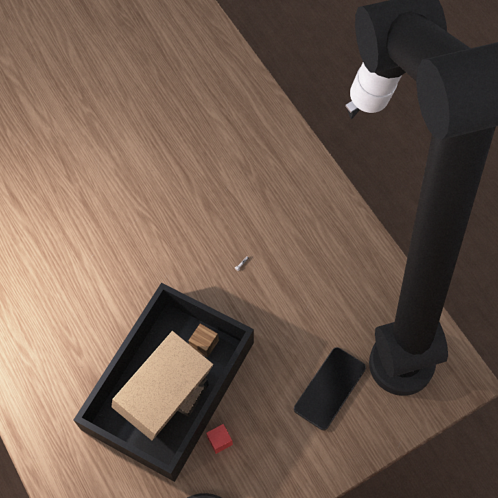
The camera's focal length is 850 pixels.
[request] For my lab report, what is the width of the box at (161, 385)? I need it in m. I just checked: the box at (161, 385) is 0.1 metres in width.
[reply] 0.1 metres wide.
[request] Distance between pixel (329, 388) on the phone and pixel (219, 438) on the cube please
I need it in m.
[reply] 0.2 metres
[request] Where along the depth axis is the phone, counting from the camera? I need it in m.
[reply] 1.6 metres.
